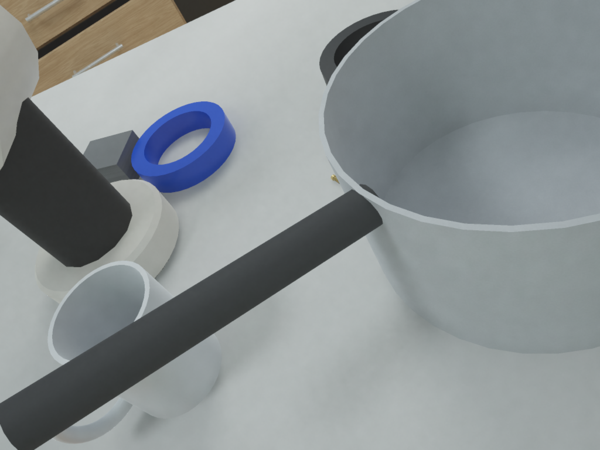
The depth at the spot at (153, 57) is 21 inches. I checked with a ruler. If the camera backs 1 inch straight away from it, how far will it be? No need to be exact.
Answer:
That would be 22 inches.
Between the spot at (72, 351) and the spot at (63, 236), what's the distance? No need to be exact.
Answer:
I get 3 inches.
